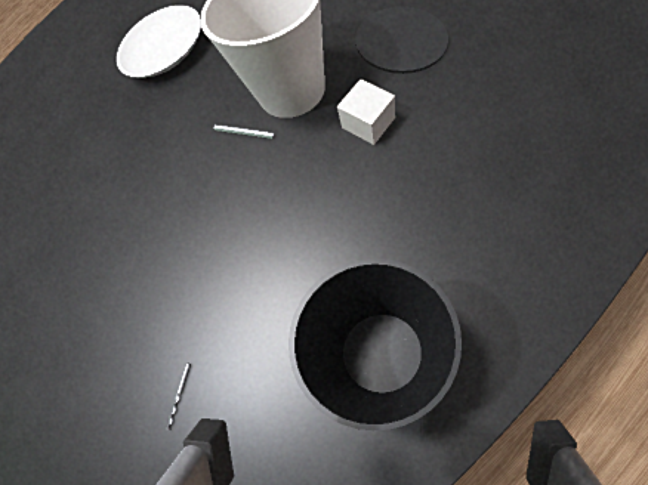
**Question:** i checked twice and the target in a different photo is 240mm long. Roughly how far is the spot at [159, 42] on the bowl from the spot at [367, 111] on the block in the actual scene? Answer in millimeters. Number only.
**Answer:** 266

